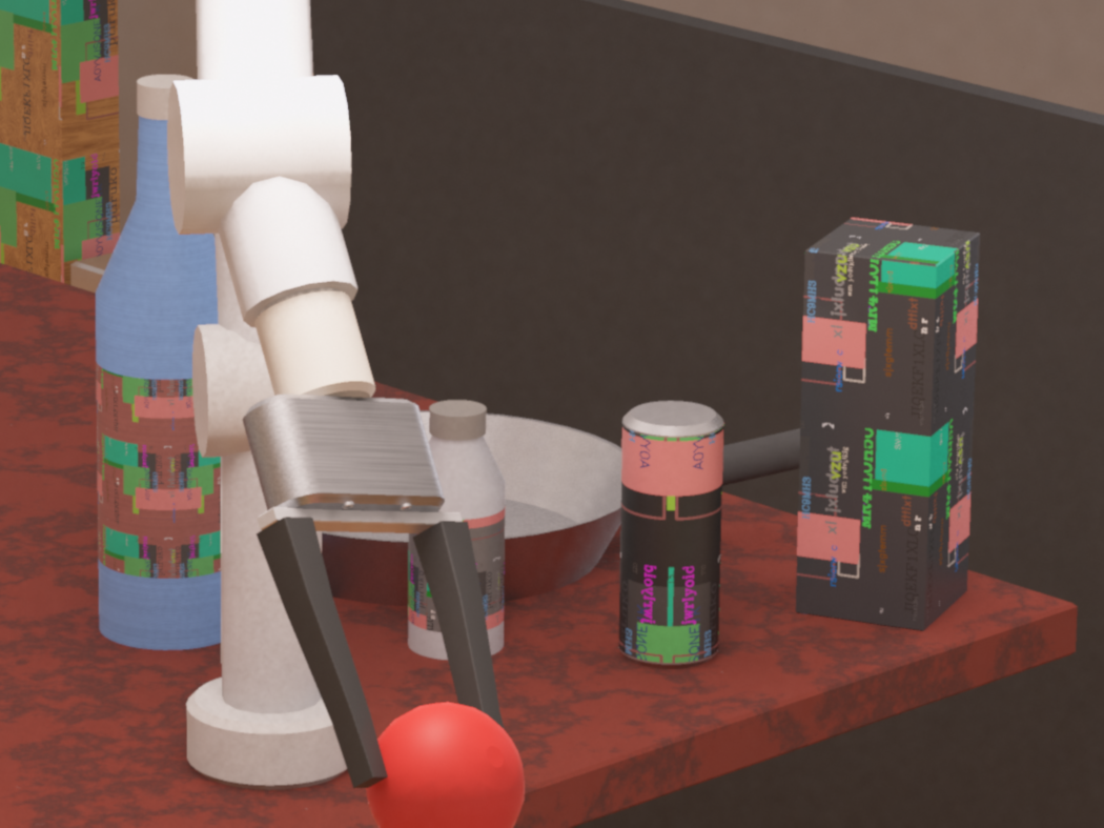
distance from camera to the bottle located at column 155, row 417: 2.98 meters.
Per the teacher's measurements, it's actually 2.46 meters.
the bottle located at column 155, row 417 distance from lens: 2.46 meters.
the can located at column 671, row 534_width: 0.04 meters.
